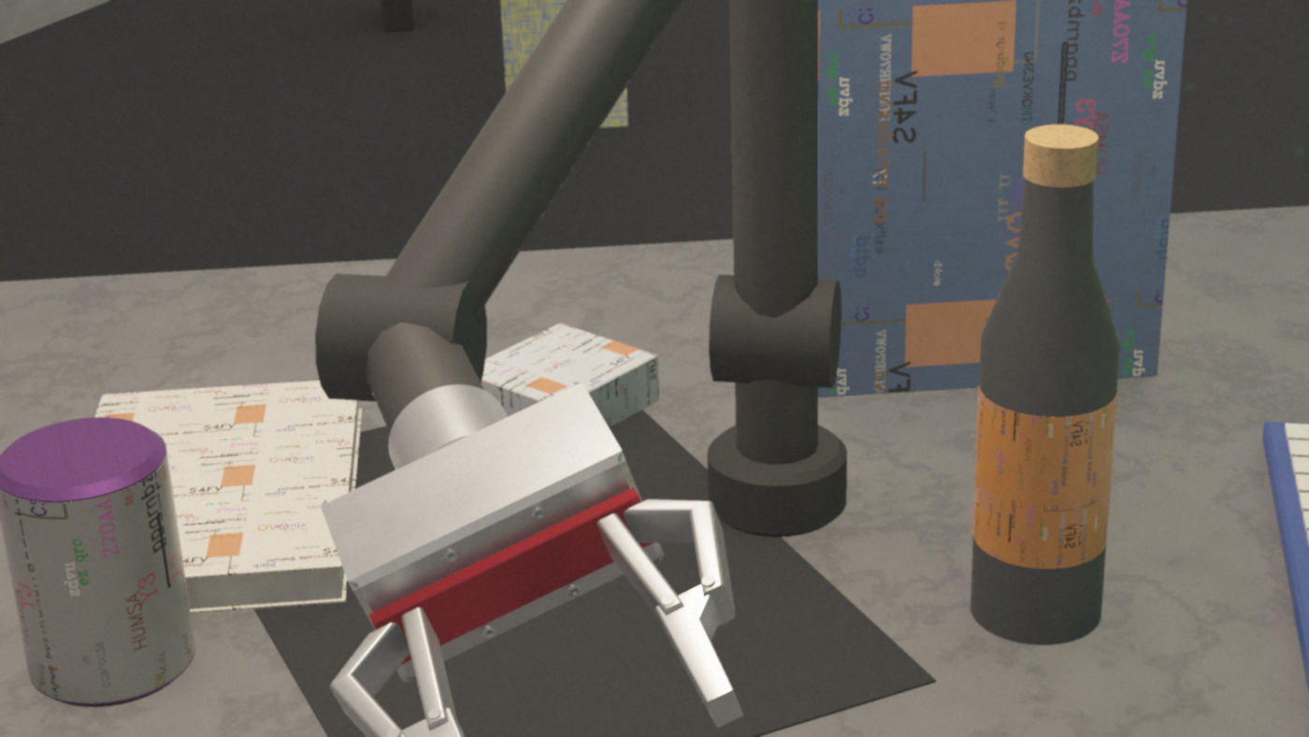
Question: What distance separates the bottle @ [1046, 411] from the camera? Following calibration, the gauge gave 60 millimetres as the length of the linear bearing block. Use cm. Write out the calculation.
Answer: Physical span ≈ 23.5 cm
Opposite edges: (1031, 643), (1064, 125)
Span in the image = √((1064 - 1031)² + (643 - 125)²) = 519 px
Focal length ≈ 2110 px
Depth = focal length × physical span / span in the image = 2110 × 23.5 / 519 = 95.5 cm
